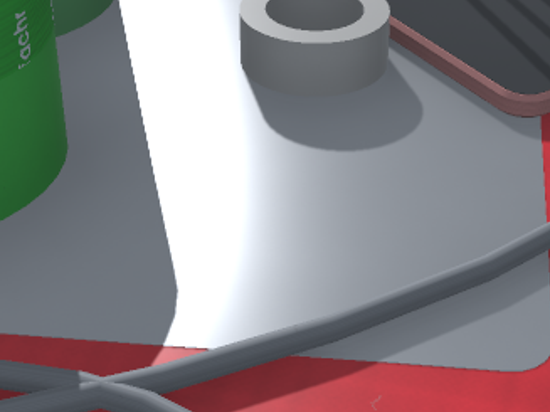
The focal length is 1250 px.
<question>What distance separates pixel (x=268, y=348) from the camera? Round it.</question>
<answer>Close to 29 cm.</answer>
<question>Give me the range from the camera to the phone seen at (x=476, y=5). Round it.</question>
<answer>The camera is 43 cm from the phone seen at (x=476, y=5).</answer>
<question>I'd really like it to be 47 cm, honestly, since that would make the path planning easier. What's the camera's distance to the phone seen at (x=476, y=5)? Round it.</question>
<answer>About 43 cm from the camera.</answer>
